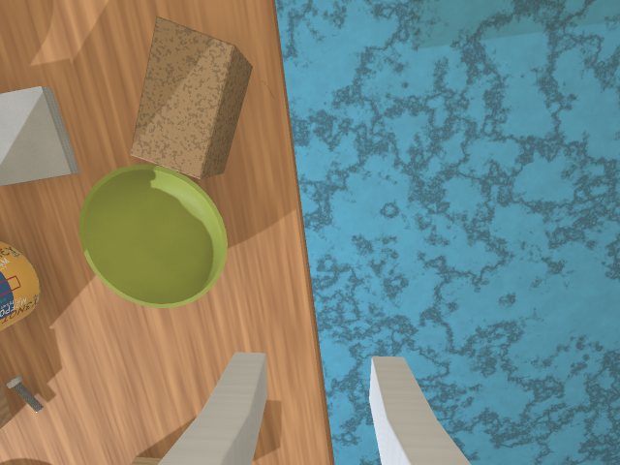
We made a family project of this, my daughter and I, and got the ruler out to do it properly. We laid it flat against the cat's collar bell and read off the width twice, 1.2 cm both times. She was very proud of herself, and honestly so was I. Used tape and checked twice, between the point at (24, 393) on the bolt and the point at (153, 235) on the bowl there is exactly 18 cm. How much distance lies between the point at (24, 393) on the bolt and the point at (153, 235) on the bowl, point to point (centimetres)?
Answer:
18 cm
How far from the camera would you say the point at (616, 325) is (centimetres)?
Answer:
~119 cm
